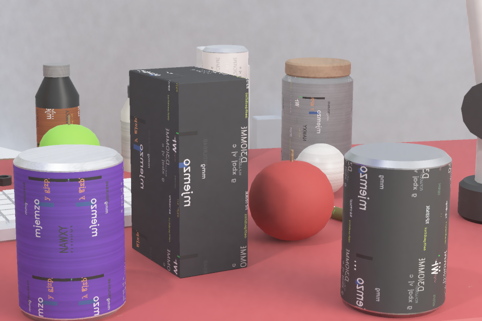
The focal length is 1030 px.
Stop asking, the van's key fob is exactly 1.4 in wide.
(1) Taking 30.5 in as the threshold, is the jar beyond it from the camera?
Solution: Yes.
